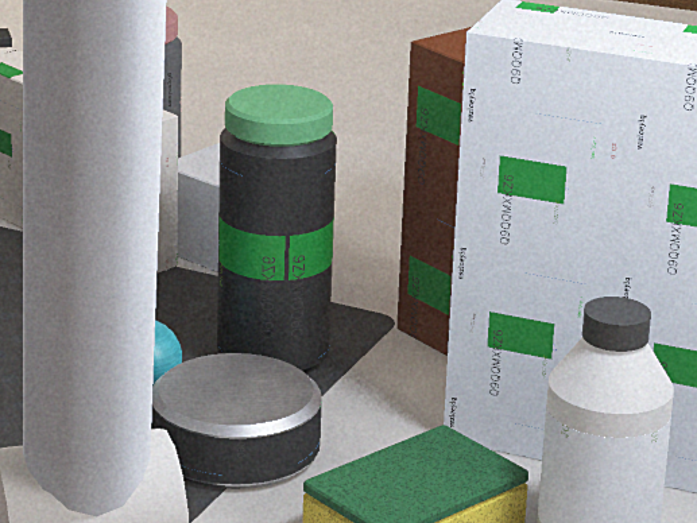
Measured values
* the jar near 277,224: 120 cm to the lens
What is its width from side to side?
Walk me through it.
Depth ≈ 120.0 cm (as stated)
Endpoints: (219, 226), (334, 228)
Span in the image = √((334 - 219)² + (228 - 226)²) = 115 px
Focal length ≈ 2220 px
Actual span = depth · span in the image / focal length = 120.0 · 115 / 2220 = 6.2 cm
